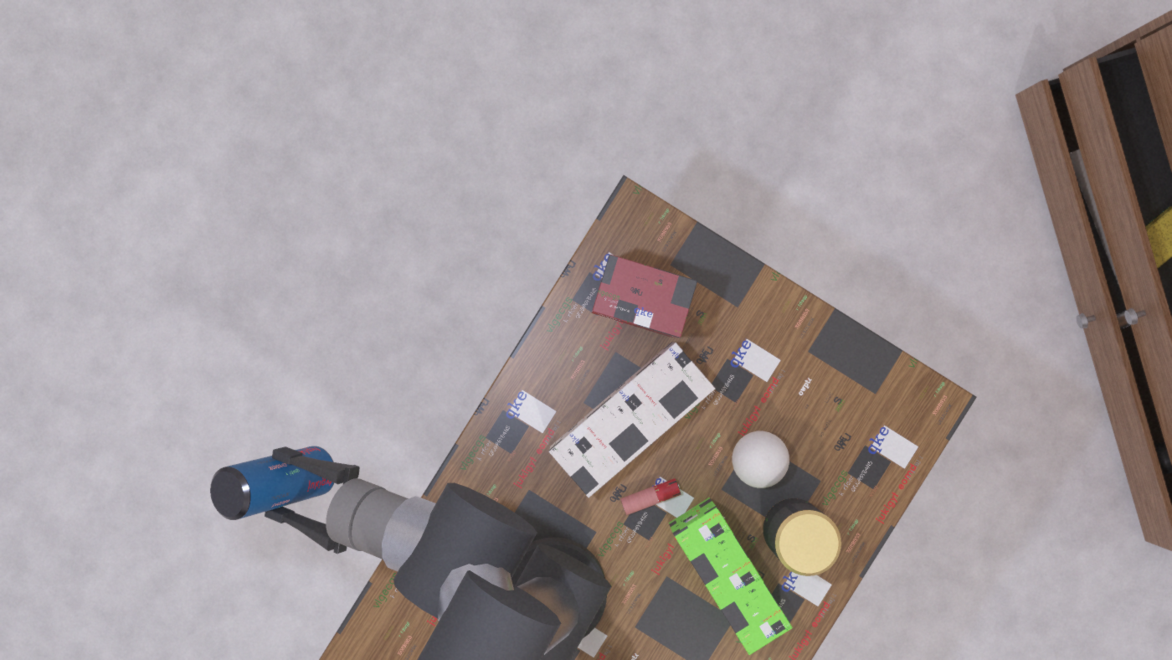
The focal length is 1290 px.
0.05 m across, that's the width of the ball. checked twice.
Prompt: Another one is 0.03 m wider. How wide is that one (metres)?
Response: 0.08 m

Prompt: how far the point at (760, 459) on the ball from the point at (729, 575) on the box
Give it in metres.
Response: 0.11 m

